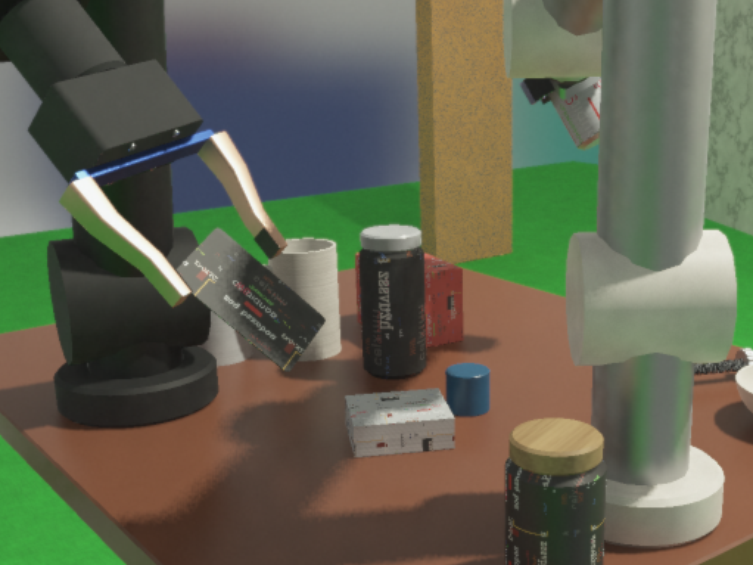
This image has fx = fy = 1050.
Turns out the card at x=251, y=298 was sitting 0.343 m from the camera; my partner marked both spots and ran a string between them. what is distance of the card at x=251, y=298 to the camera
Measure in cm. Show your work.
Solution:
Depth = 34.3 cm (given)
Answer: 34.3 cm
